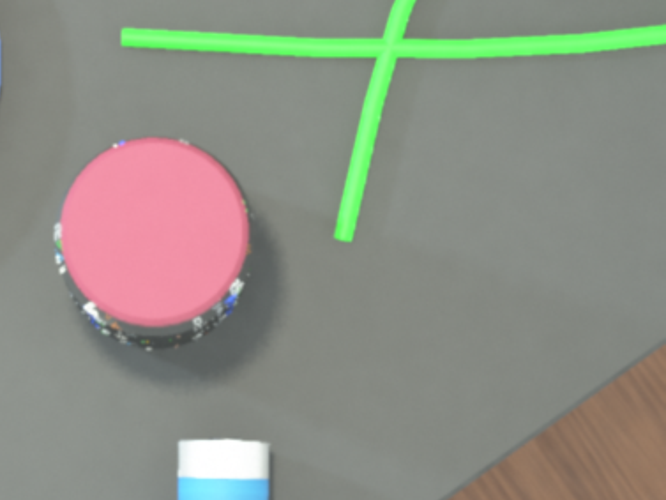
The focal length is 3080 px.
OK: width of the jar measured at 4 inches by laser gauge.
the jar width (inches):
4
